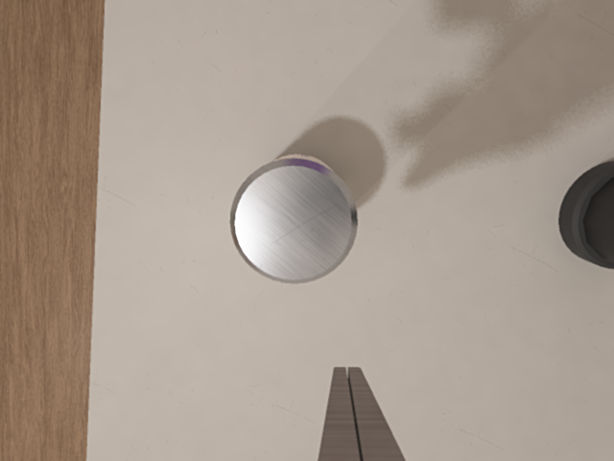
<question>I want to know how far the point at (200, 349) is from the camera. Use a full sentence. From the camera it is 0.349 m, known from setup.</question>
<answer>The range from the camera to the point at (200, 349) is 0.349 m.</answer>
